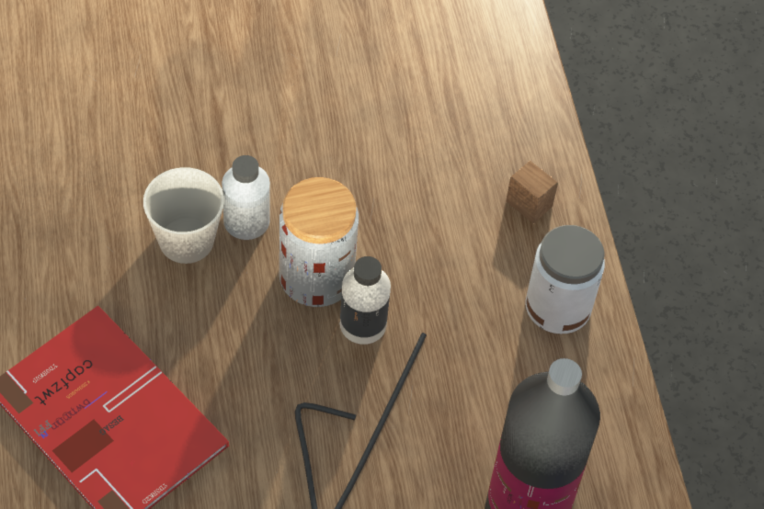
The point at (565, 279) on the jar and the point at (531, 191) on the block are 0.17m apart.
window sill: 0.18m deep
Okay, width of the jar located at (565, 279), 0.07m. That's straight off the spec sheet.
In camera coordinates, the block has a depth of 1.99m.
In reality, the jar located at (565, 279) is 0.07m wide.
